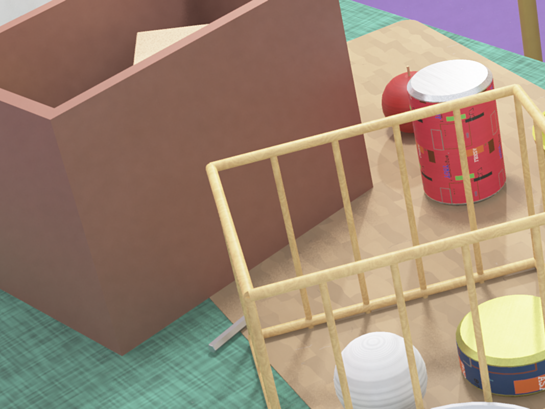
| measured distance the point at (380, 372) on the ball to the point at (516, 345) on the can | 11 centimeters |
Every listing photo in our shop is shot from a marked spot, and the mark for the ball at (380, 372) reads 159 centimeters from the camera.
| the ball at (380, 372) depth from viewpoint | 159 centimeters |
